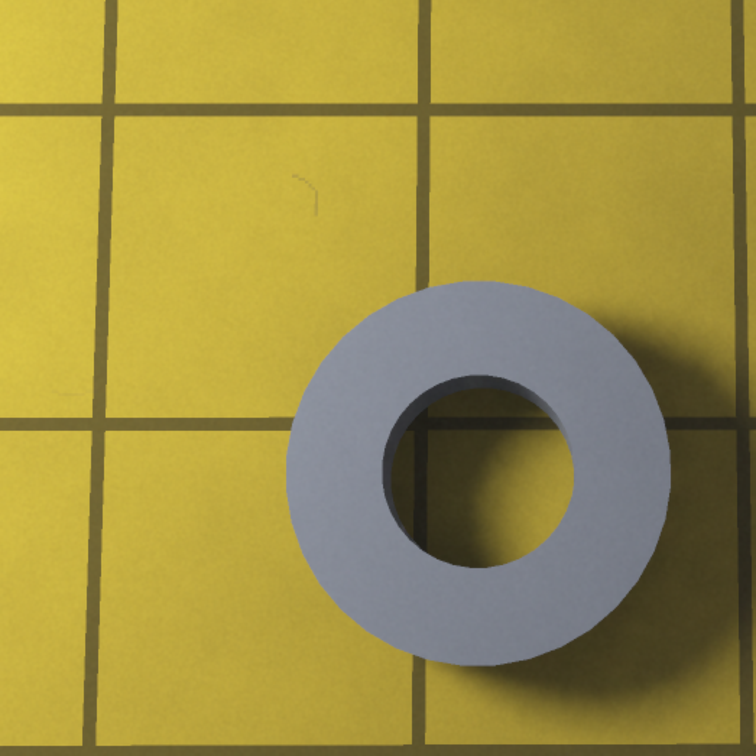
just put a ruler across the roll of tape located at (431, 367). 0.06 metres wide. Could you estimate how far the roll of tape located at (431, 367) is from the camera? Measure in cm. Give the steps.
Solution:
True size ≈ 6.0 cm (as stated)
Edges: (286, 473), (669, 473)
Size in pixels = 669 - 286 = 383 px
Focal length ≈ 2120 px
Depth = focal length × true size / size in pixels = 2120 × 6.0 / 383 = 33.2 cm
